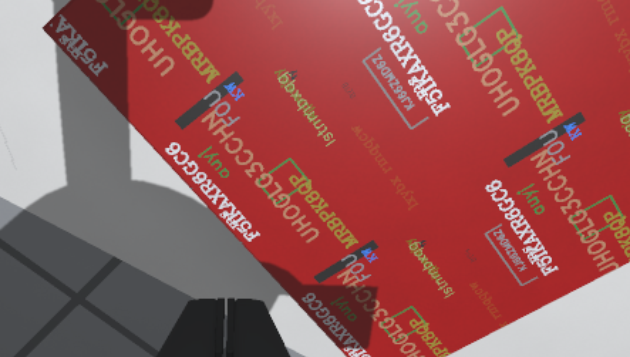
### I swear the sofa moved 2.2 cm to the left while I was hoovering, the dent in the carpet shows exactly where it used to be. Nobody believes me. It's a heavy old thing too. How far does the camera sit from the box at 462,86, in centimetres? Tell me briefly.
The camera is separated from the box at 462,86 by 14.2 cm.

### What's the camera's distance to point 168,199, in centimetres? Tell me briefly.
Relative to the camera, point 168,199 sits at a depth of 19.5 cm.

